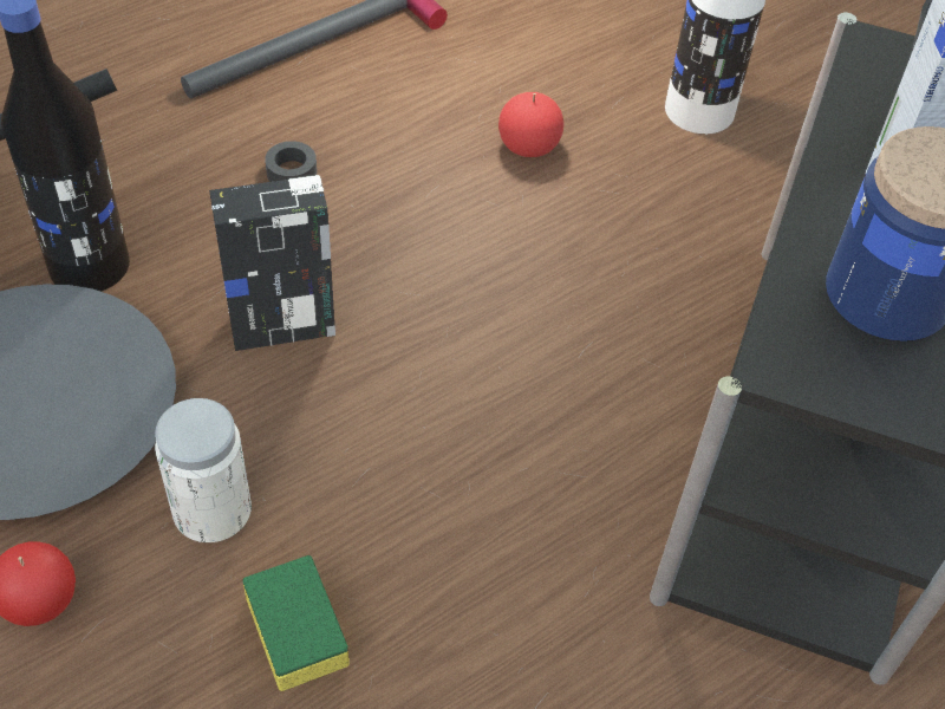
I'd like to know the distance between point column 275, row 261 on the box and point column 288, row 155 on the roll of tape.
26 centimetres.
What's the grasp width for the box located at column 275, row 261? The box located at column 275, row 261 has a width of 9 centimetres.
9 centimetres.
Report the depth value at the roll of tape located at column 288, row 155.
131 centimetres.
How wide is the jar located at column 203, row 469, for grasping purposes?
6 centimetres.
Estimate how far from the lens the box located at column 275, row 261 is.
108 centimetres.
